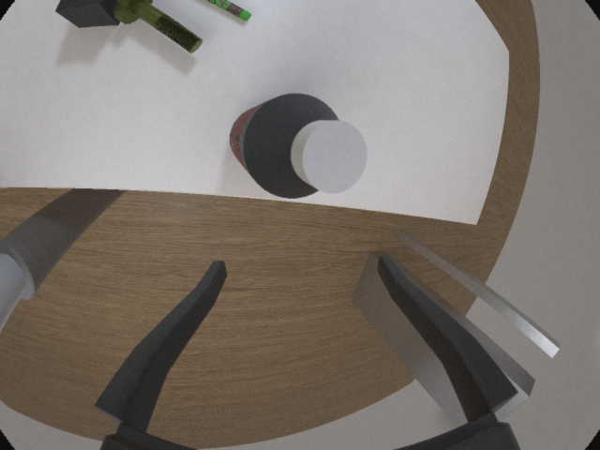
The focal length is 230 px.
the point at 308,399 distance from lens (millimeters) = 2073
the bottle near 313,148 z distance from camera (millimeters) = 81
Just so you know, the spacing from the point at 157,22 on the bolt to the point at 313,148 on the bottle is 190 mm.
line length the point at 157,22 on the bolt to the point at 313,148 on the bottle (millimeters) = 190
